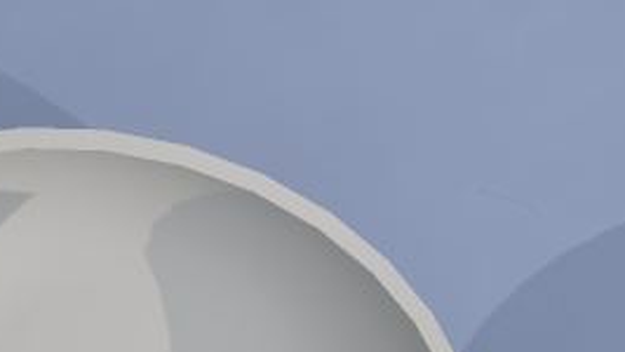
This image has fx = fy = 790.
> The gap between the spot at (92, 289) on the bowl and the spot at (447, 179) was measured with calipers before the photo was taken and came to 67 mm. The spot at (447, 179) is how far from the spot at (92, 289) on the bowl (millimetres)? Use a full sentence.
Measured point to point, the spot at (92, 289) on the bowl and the spot at (447, 179) are 67 millimeters apart.
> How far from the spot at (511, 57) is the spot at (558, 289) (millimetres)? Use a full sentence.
Measured point to point, the spot at (558, 289) and the spot at (511, 57) are 46 millimeters apart.
